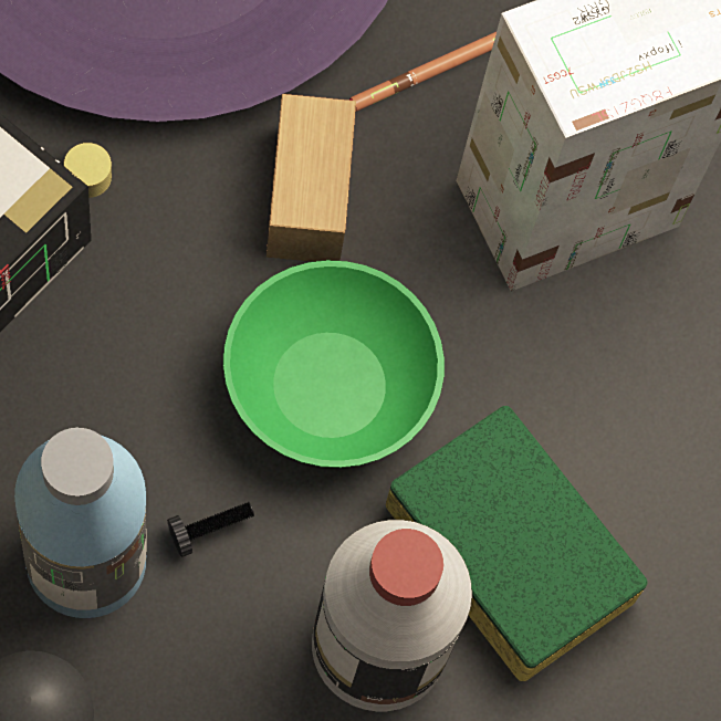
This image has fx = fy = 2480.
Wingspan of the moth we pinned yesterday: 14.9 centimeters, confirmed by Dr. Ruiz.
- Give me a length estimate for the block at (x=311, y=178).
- Estimated 8 centimeters.
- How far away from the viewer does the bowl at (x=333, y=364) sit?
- The camera is 120.2 centimeters from the bowl at (x=333, y=364).
